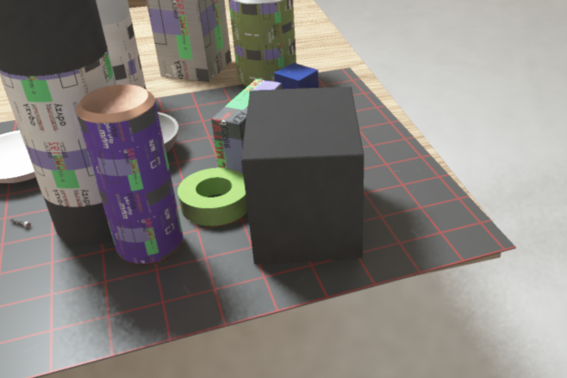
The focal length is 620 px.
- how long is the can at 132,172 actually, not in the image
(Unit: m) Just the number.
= 0.139
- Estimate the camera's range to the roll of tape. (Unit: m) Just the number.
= 0.562
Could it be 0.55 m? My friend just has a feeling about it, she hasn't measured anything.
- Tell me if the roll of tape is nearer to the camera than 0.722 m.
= yes
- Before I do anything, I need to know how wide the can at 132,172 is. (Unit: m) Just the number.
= 0.052
